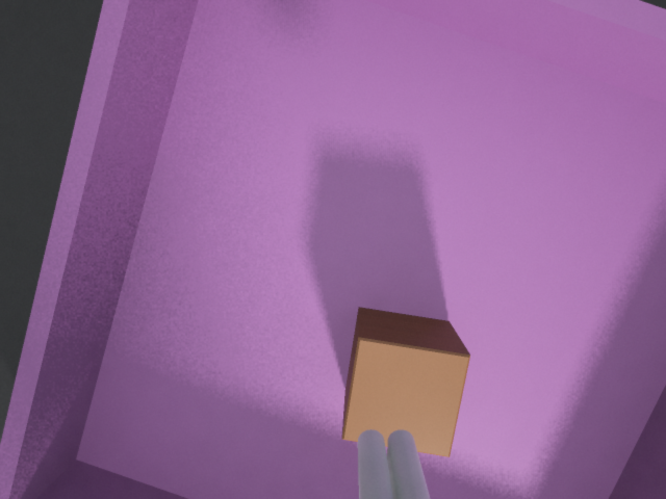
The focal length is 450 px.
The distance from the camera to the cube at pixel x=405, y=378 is 16 centimetres.
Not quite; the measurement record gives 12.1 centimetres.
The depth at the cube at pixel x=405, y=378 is 12.1 centimetres.
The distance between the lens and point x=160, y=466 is 16.3 centimetres.
